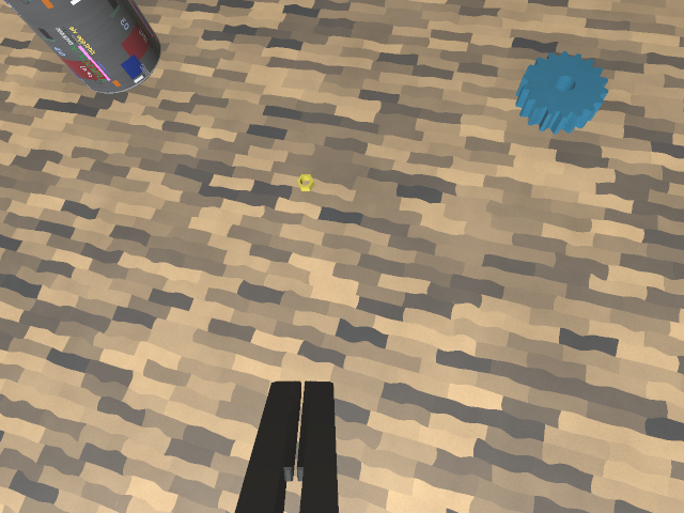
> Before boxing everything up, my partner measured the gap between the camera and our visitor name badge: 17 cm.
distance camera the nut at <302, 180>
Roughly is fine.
28 cm
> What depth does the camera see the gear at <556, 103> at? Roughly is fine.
26 cm
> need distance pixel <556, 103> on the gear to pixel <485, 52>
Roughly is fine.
7 cm
